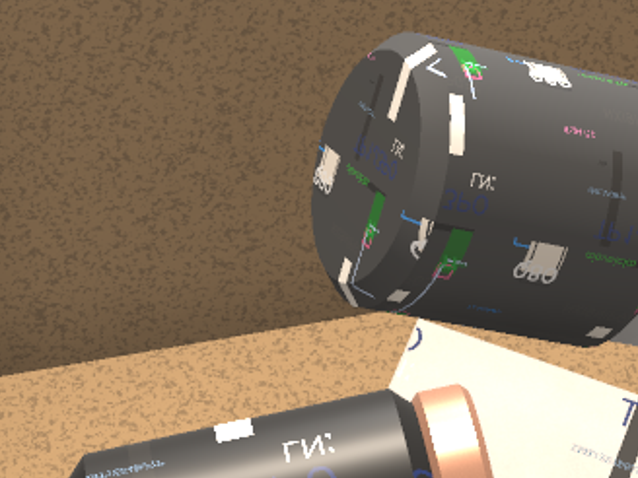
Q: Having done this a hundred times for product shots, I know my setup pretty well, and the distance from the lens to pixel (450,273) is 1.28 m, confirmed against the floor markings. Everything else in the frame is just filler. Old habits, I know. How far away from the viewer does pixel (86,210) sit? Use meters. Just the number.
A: 1.5
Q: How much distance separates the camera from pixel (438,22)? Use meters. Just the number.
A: 1.47
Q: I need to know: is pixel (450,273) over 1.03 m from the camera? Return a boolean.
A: true
